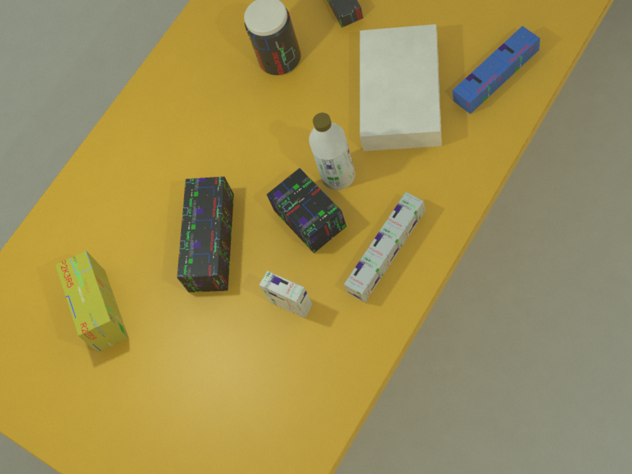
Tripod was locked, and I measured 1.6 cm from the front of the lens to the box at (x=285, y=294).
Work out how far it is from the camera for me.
It looks closer to 1.59 m, so I'd double-check that 1.6 cm.
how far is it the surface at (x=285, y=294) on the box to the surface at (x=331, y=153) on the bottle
I'd say 0.25 m.
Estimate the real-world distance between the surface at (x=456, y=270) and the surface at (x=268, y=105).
0.71 m
